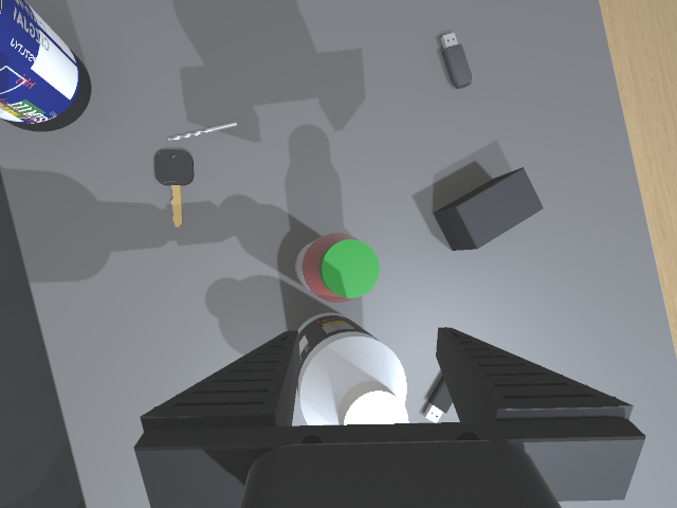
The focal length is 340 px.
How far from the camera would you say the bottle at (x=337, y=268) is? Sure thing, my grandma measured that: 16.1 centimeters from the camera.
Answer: 16.1 centimeters
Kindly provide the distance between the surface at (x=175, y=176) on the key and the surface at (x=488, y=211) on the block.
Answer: 22.8 centimeters
